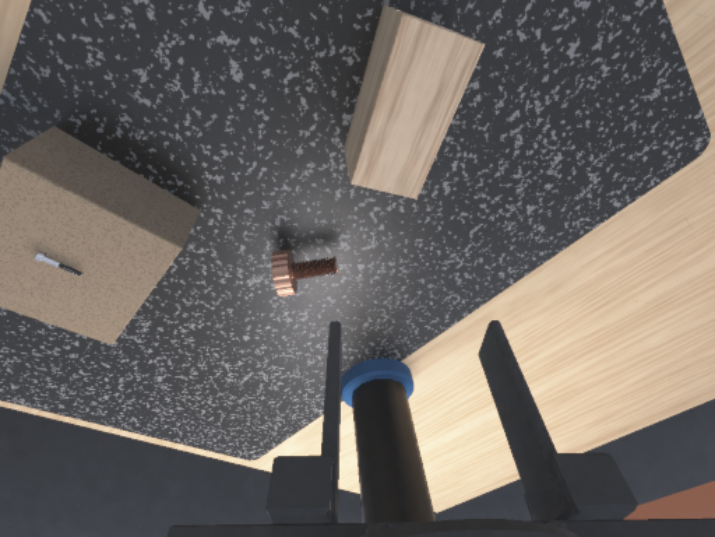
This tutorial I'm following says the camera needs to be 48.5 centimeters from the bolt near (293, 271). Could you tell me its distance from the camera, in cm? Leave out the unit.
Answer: 29.5
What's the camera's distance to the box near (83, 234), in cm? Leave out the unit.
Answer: 22.4
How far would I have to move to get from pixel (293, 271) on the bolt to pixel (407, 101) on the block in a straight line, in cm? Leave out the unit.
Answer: 16.1
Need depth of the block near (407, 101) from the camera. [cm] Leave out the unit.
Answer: 18.8
